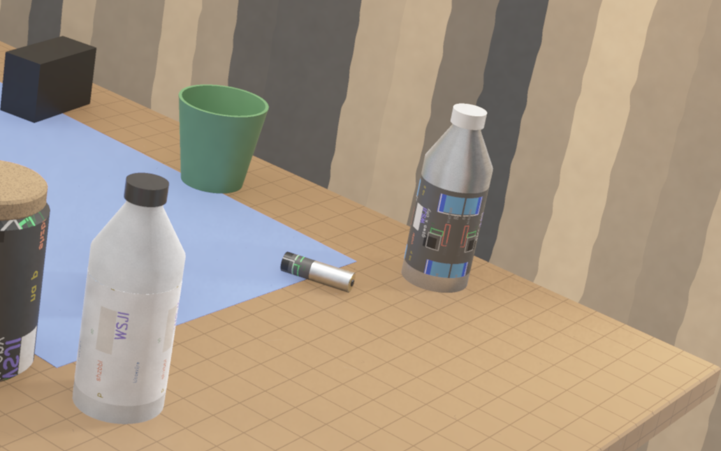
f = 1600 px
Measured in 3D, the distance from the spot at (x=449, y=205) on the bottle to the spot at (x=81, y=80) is 49.1 centimetres.
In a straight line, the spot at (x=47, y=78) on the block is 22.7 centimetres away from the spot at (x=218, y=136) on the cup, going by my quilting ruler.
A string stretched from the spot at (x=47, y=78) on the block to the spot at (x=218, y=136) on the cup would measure 22.7 centimetres.
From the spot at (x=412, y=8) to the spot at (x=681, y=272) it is 42.6 centimetres.
